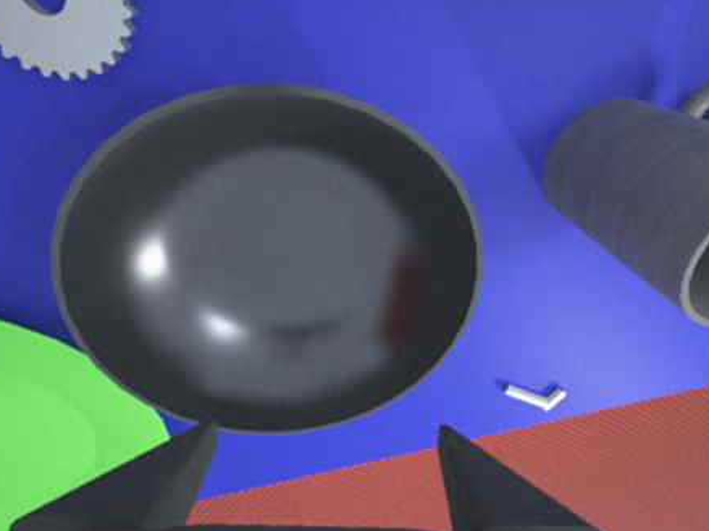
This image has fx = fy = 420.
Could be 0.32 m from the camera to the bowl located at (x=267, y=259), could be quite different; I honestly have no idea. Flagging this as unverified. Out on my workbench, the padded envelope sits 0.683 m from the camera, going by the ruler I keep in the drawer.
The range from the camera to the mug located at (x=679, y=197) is 0.16 m.
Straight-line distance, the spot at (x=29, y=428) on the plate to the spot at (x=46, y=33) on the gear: 0.248 m.
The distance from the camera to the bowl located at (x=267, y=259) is 0.243 m.
